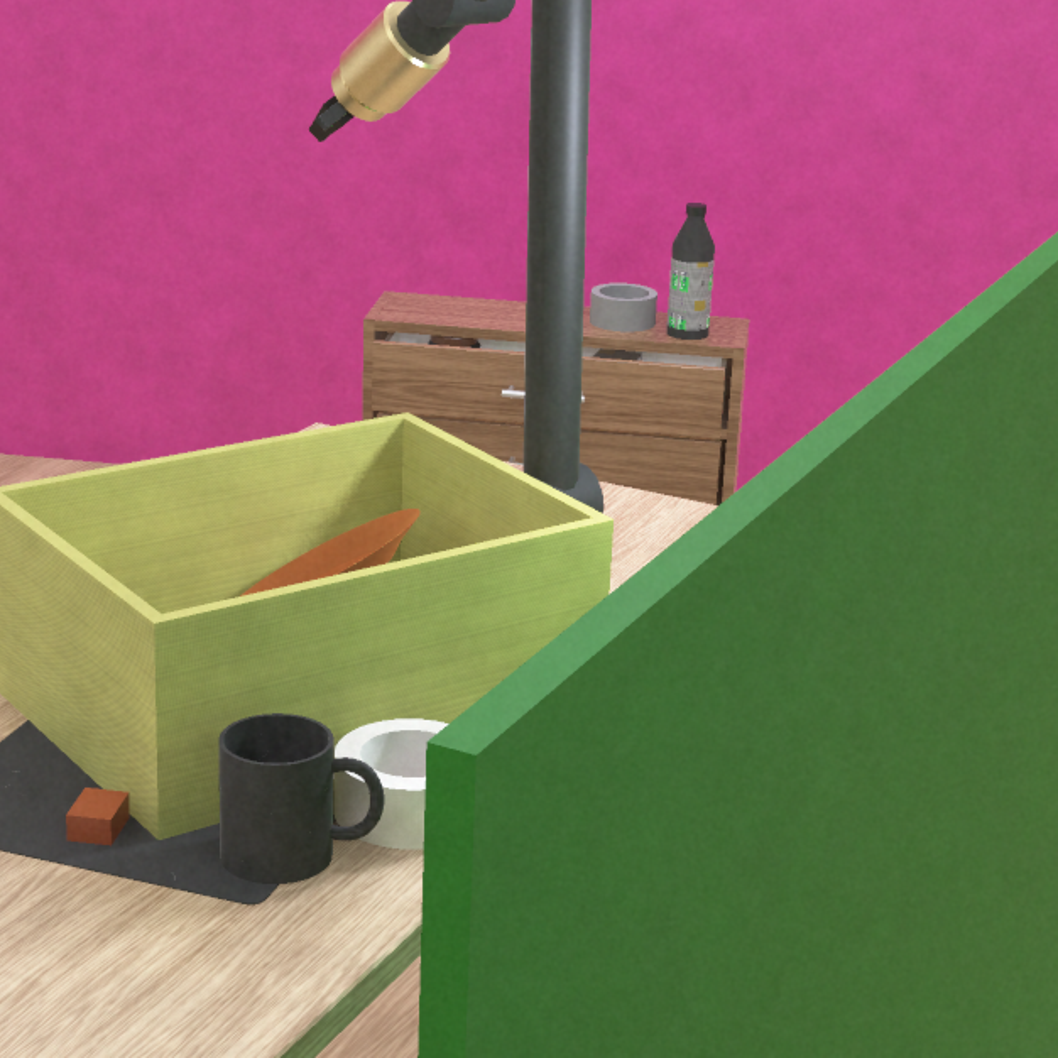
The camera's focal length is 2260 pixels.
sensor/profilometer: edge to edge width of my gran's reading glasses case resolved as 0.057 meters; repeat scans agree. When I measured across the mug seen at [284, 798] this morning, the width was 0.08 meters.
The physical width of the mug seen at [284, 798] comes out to 0.08 meters.
